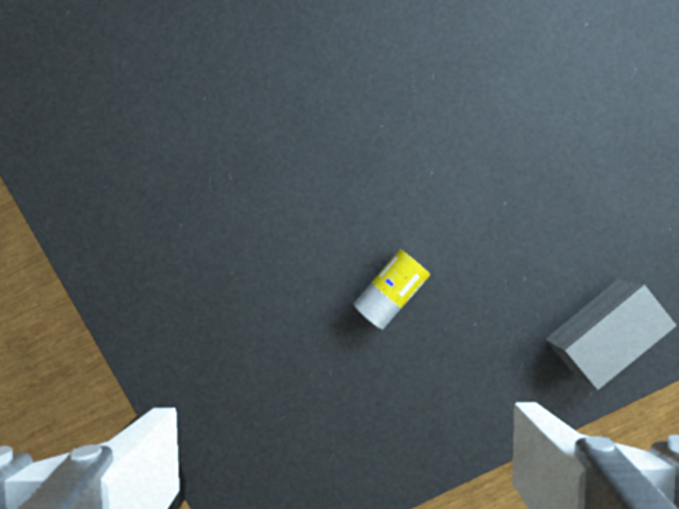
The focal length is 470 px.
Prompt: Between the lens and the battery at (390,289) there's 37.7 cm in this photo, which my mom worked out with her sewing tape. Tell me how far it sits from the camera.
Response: According to the information above, 37.7 cm.

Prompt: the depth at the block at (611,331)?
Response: The depth is 37.1 cm.

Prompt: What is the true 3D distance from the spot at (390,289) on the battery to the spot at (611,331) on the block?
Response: Straight line: 18.3 cm.

